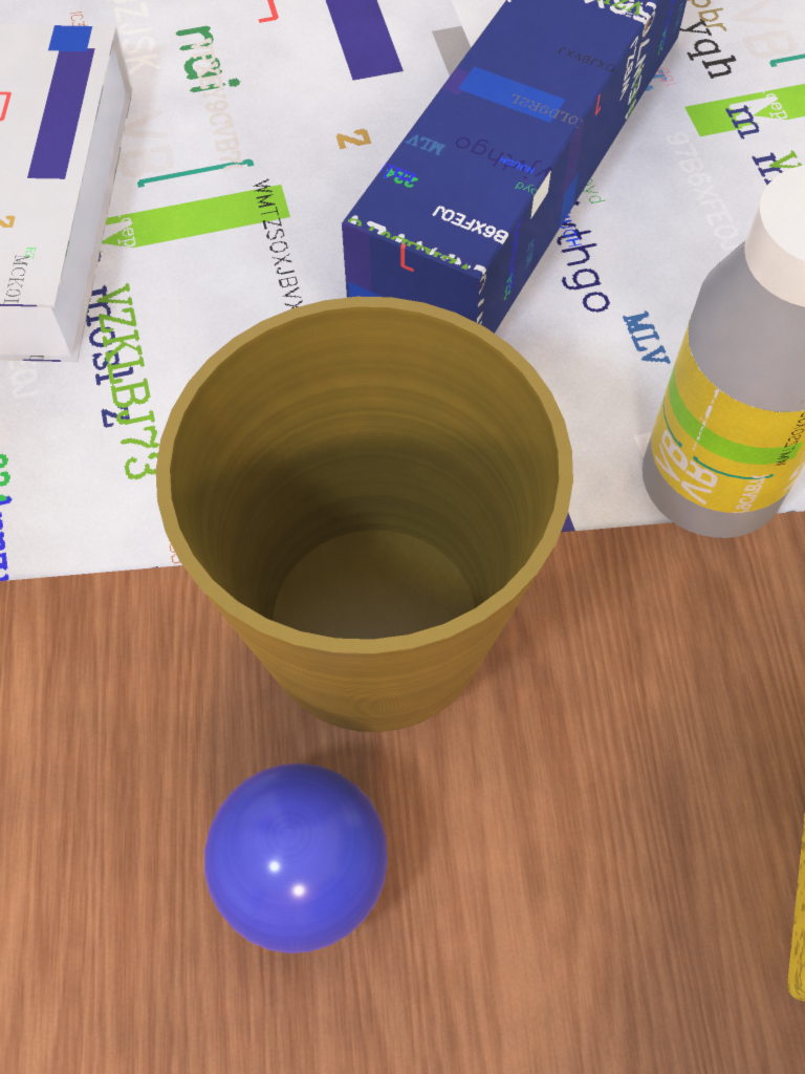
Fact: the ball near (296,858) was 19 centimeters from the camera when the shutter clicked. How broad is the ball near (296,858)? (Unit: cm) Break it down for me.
Distance from the camera: about 19.0 cm, as given
Edges: (204, 857), (387, 857)
Size in the image = 387 - 204 = 183 px
Focal length: about 1170 px
Real size = distance from the camera * size in the image / focal length = 19.0 * 183 / 1170 = 3.0 cm
